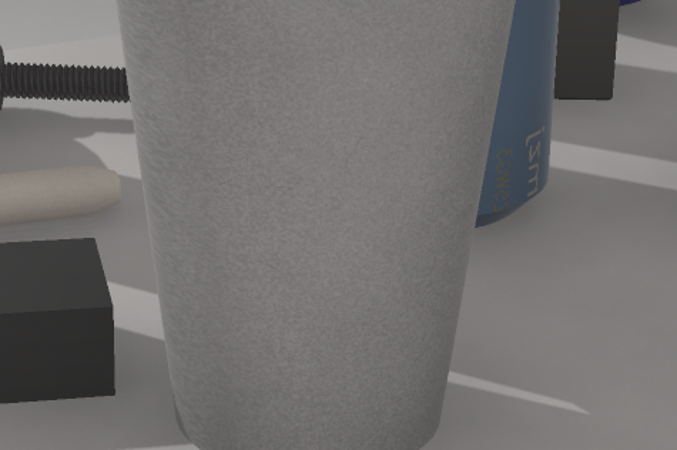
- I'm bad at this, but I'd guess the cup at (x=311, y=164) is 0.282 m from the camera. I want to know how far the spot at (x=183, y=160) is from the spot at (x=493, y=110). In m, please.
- approximately 0.057 m
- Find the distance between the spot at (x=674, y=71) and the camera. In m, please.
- approximately 0.629 m
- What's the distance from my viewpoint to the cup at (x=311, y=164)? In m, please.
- approximately 0.361 m
